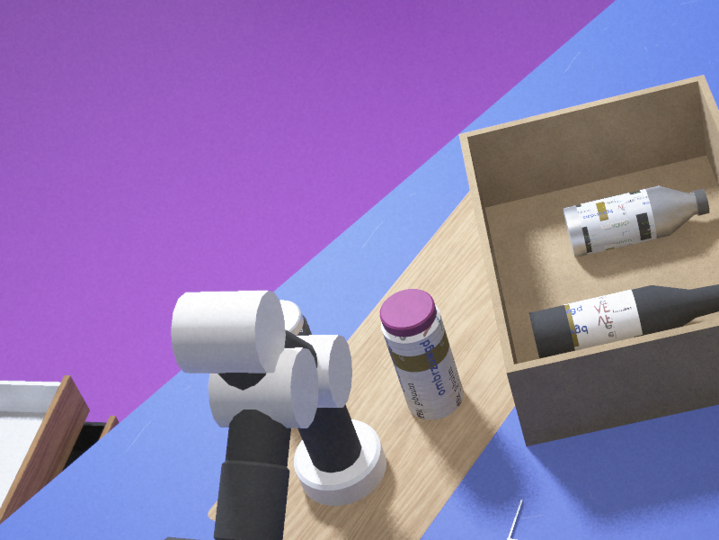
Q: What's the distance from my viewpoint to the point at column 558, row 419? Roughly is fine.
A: approximately 1.6 meters
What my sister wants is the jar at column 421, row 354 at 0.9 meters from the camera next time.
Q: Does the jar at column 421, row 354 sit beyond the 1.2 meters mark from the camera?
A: yes
